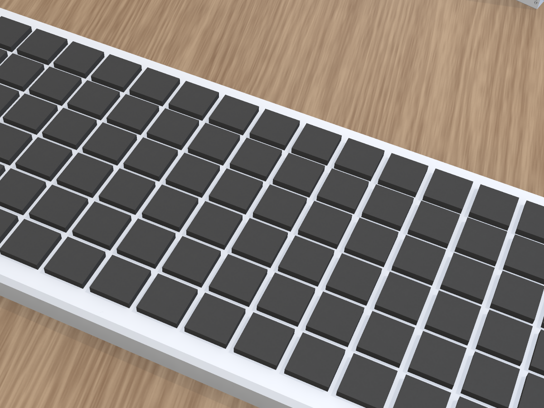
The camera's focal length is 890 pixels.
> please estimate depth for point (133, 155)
360 mm
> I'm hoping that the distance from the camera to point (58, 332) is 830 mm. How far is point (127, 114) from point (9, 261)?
83 mm
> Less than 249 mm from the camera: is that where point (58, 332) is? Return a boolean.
false
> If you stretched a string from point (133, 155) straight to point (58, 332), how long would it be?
78 mm
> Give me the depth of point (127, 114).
374 mm
